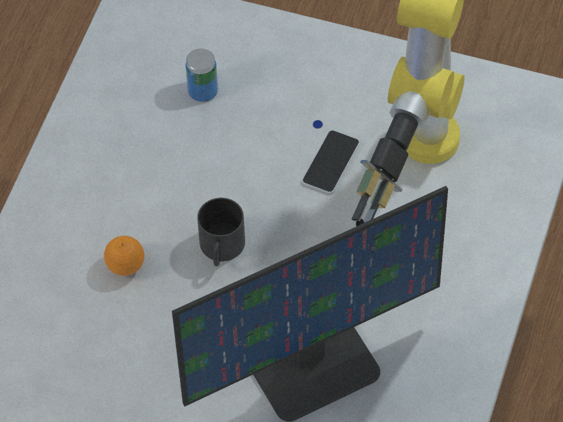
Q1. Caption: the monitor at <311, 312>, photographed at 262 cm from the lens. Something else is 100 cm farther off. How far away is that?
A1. 362 cm

